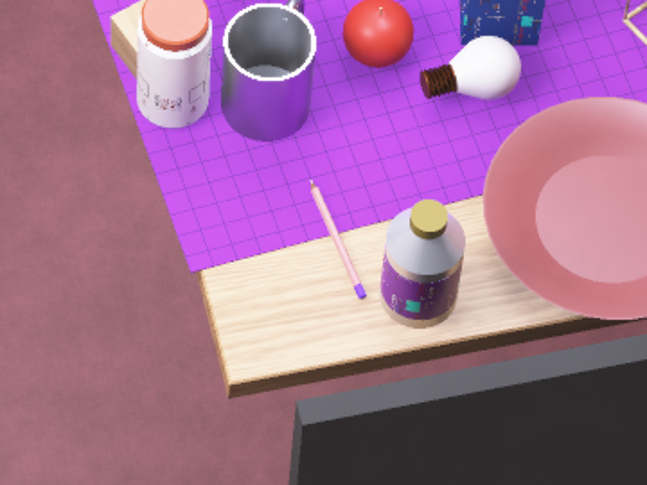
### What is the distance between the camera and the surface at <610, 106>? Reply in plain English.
The surface at <610, 106> has a depth from the camera of 3.56 meters.

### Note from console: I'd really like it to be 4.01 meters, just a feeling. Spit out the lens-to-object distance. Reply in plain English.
The surface at <610, 106> is at a depth of 3.56 meters.

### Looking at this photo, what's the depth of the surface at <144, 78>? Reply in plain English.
The depth of the surface at <144, 78> is 3.5 meters.

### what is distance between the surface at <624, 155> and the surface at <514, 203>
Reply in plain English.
Measured point to point, the surface at <624, 155> and the surface at <514, 203> are 0.11 meters apart.

